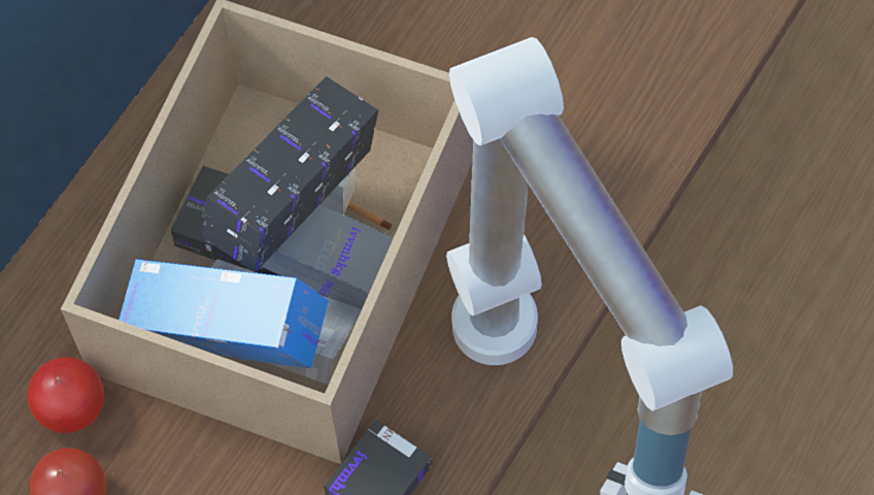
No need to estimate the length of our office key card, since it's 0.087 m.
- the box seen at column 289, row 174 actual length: 0.22 m
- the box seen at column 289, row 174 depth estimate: 2.33 m
